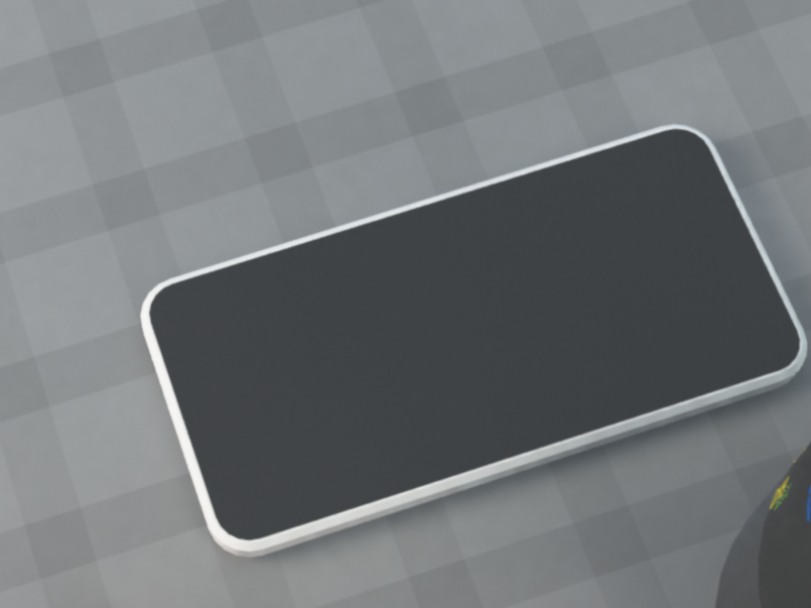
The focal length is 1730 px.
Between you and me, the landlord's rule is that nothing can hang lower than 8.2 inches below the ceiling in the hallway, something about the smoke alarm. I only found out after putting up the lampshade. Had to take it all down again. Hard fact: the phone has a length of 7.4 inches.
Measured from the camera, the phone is 20.6 inches away.
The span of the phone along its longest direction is 7.4 inches.
